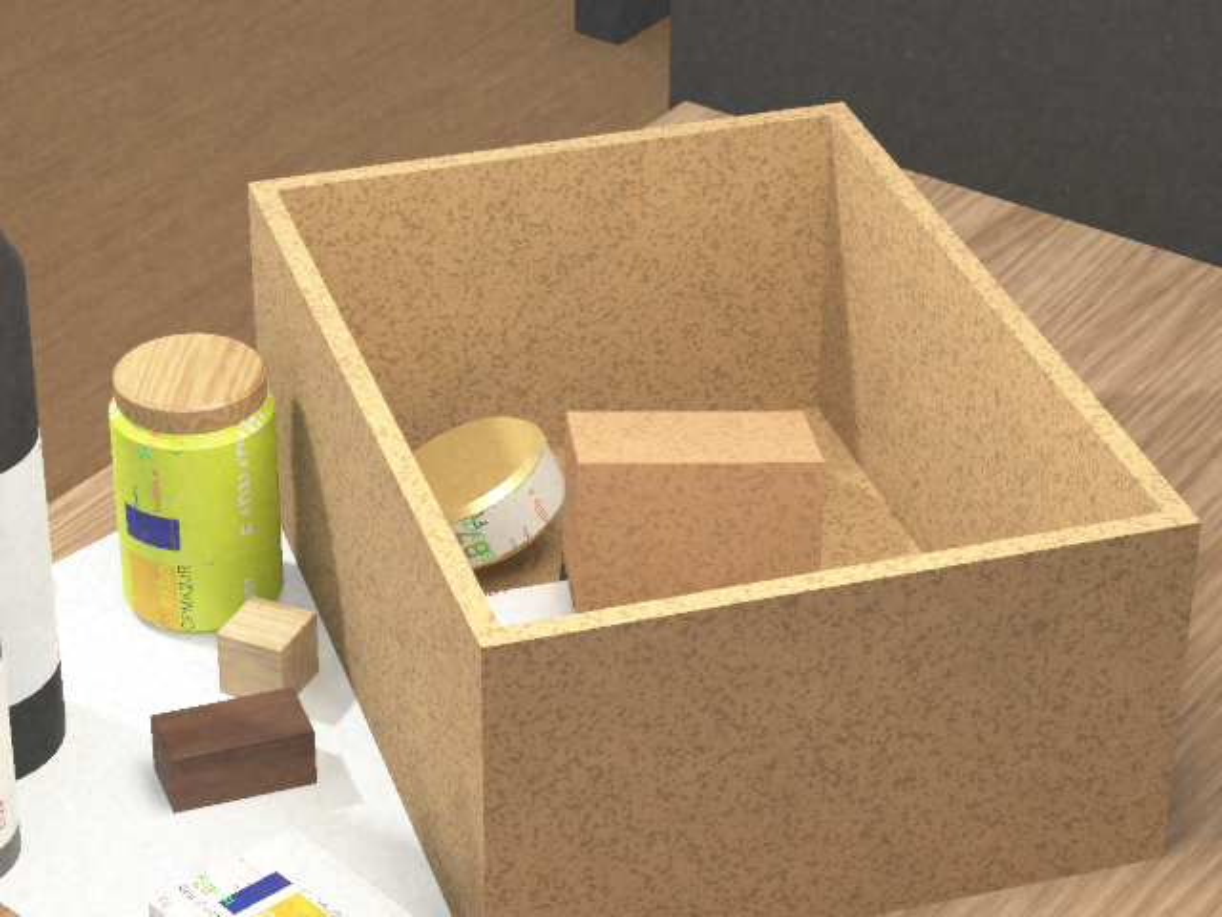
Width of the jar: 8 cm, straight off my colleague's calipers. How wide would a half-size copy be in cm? 4
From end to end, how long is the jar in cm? 15
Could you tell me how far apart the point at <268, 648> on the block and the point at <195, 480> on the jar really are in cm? 9
